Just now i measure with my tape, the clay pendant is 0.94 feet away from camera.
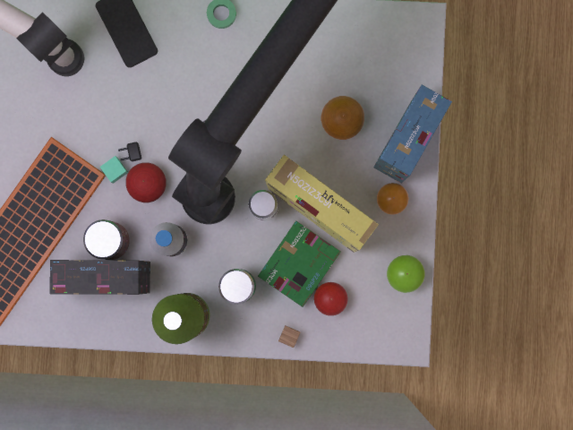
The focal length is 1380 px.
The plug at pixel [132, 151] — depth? Around 8.7 feet.
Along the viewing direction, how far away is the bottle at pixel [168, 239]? Around 8.2 feet.
